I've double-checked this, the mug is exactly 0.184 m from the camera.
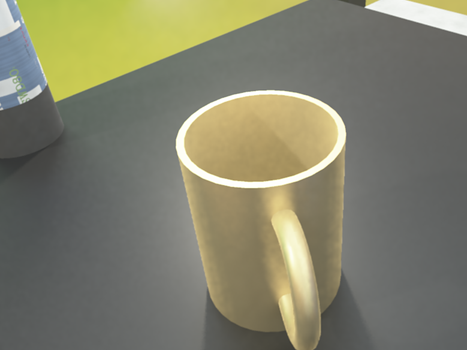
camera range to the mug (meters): 0.184
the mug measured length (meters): 0.116
